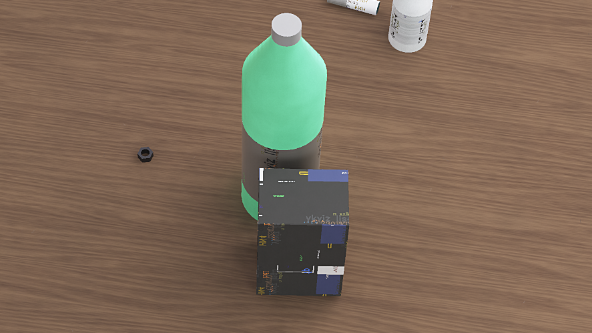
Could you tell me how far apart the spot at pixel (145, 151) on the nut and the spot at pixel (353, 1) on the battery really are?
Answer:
Roughly 1.1 feet
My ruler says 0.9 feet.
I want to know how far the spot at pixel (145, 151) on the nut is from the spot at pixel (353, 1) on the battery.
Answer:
0.9 feet
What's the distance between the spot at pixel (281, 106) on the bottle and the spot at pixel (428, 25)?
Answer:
Roughly 1 foot
